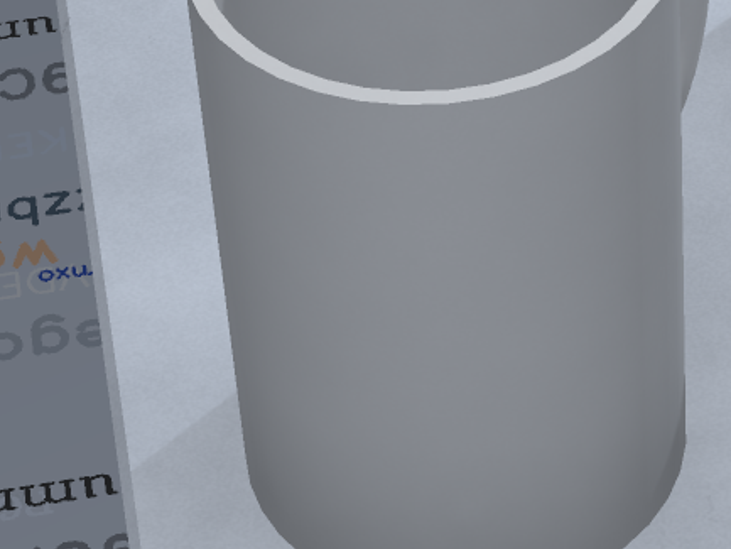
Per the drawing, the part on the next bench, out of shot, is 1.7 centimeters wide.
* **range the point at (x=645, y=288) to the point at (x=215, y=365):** 10.2 centimeters.
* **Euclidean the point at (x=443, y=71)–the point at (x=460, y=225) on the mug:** 8 centimeters.
